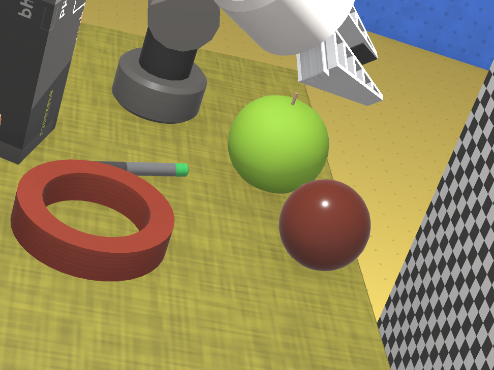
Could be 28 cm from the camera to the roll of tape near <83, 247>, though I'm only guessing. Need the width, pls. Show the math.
Depth ≈ 78.9 cm
Edge pixels: (13, 202), (169, 238)
Span in the image = √((169 - 13)² + (238 - 202)²) = 160 px
Focal length ≈ 1170 px
Physical span = depth × span in the image / focal length = 78.9 × 160 / 1170 = 10.8 cm
